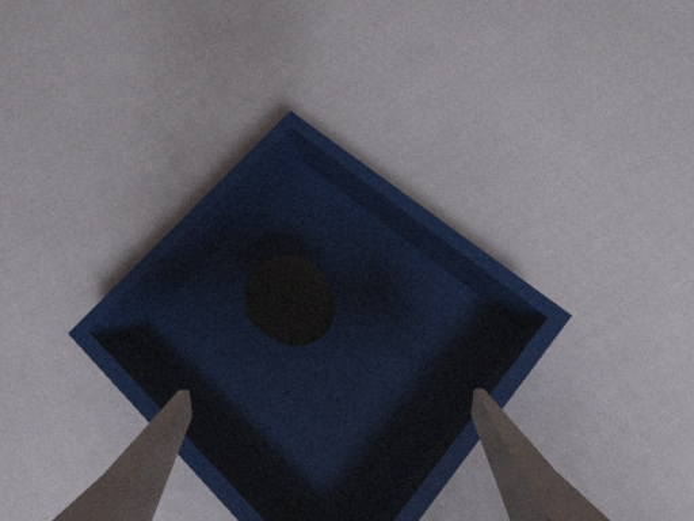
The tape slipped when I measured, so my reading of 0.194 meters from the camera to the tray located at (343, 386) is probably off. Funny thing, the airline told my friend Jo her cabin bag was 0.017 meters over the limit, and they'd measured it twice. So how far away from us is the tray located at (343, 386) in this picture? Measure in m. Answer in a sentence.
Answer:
The range from the camera to the tray located at (343, 386) is 0.233 meters.
